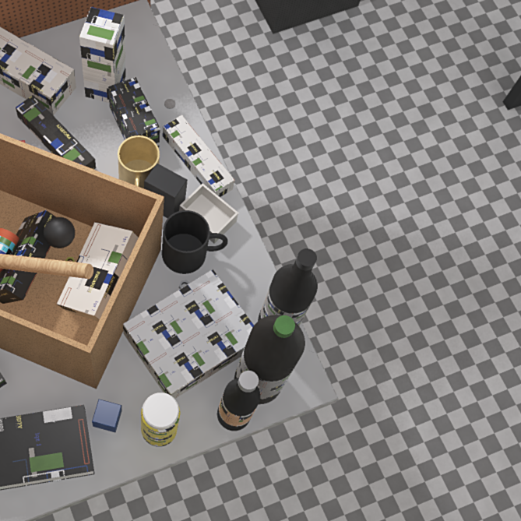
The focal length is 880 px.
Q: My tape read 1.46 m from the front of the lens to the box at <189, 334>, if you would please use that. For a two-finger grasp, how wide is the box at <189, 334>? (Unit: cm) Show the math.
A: Depth = 146.0 cm, as given
Endpoints: (144, 364), (237, 304)
Apparent span = sqrt((237 - 144)^2 + (364 - 304)^2) = 111 px
Real span = depth * apparent span / focal length = 146.0 * 111 / 880 = 18.4 cm
